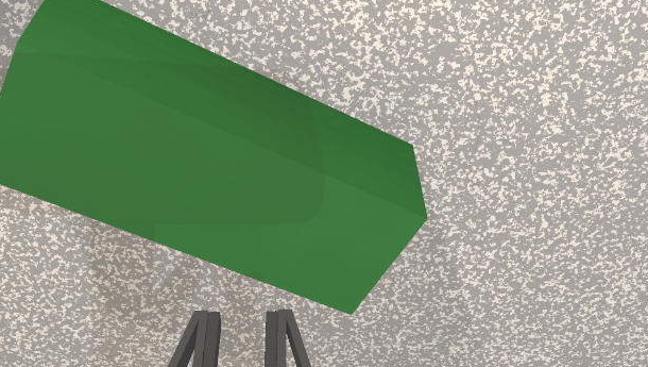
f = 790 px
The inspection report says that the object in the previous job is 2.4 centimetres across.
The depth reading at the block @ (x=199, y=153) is 18.2 centimetres.
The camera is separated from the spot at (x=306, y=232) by 19.6 centimetres.
